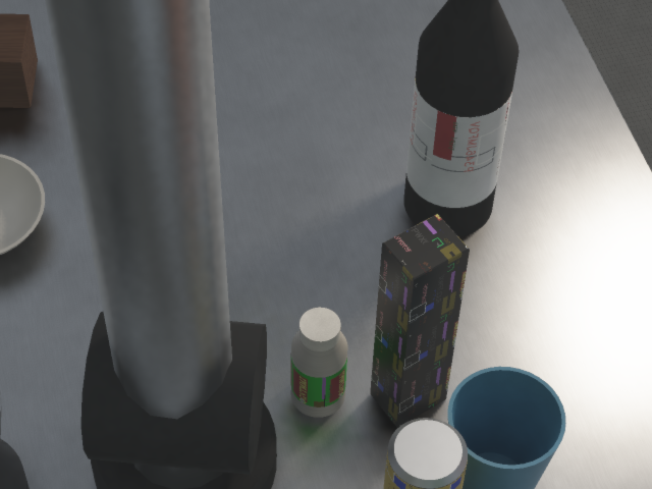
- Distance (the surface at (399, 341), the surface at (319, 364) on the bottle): 7 centimeters.
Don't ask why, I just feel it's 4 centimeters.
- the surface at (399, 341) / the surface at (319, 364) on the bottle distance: 7 centimeters.
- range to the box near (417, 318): 105 centimeters.
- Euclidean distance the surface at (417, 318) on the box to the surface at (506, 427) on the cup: 13 centimeters.
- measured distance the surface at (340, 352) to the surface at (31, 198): 32 centimeters.
